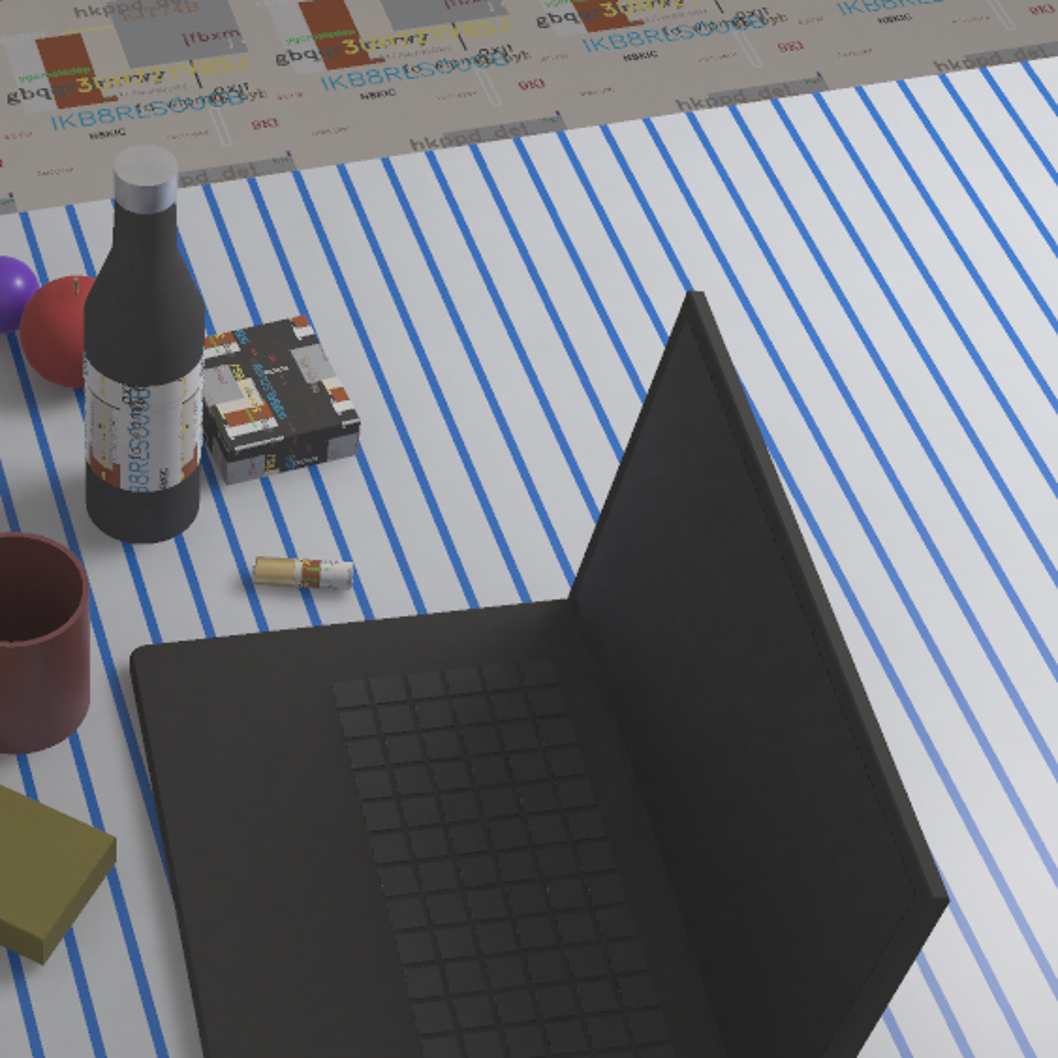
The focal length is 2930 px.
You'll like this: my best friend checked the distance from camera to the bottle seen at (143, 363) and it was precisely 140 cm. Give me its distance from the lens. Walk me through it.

Distance = 140.0 cm (as stated)
So the depth is 140.0 cm.
